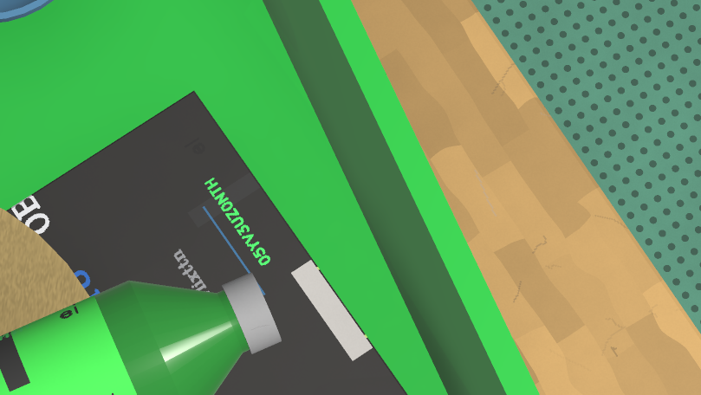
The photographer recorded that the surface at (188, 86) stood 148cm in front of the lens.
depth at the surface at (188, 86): 148cm
